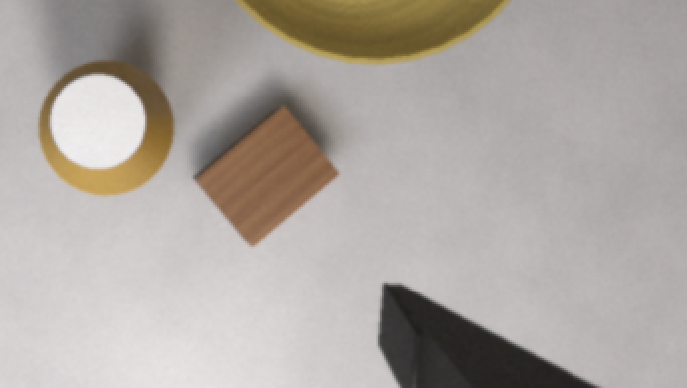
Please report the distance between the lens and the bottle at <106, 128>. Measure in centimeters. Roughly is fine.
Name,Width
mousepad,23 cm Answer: 22 cm
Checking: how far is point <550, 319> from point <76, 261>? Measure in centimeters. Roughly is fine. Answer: 26 cm
